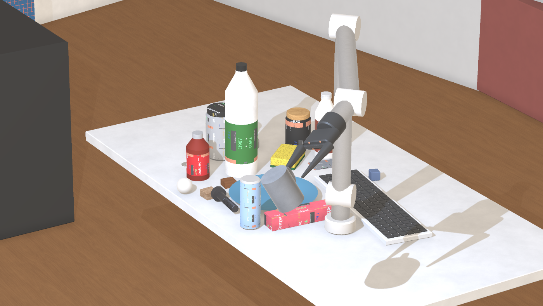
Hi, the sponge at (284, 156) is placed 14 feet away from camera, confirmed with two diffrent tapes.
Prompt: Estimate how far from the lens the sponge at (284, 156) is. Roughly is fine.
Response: 14 feet

